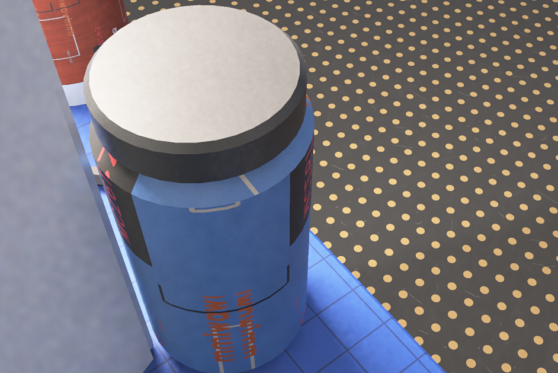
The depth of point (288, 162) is 180 mm.
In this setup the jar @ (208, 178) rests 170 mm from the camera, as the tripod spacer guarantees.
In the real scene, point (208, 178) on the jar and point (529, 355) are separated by 1128 mm, point to point.
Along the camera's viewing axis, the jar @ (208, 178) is 170 mm out.
